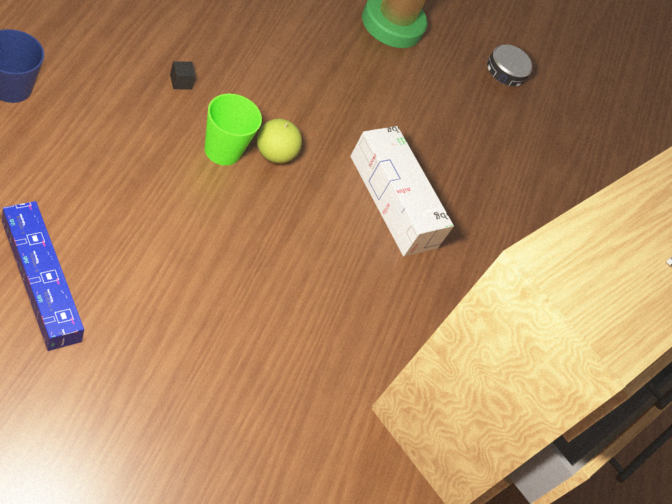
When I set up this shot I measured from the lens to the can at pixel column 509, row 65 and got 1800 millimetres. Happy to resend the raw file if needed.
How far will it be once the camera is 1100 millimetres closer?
700 millimetres
